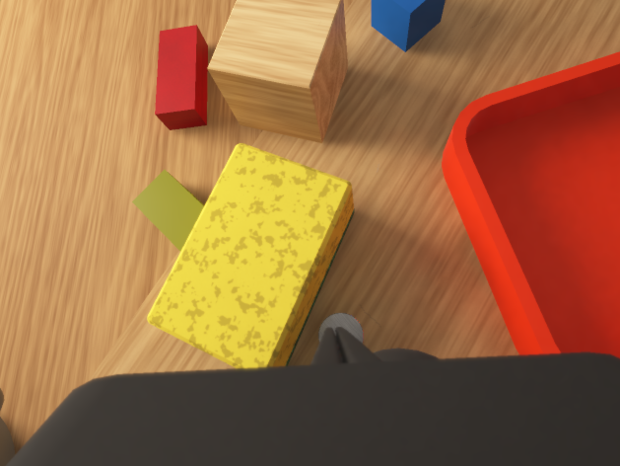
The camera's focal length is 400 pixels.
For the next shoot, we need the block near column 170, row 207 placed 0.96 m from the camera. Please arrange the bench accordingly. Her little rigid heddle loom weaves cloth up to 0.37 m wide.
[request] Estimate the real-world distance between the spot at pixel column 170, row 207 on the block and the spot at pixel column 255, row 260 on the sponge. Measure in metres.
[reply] 0.07
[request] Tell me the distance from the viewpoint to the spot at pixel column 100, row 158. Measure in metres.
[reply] 0.26
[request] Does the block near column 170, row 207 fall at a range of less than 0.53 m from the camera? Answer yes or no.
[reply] Yes
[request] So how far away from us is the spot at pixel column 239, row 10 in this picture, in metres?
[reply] 0.2
